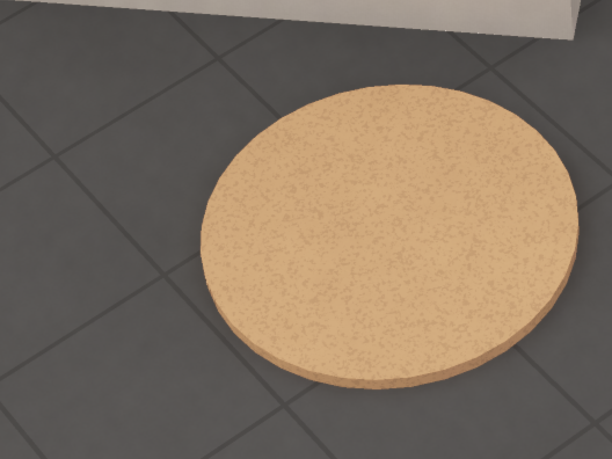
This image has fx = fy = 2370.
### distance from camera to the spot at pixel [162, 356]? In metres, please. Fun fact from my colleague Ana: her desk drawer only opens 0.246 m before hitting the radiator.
0.596 m

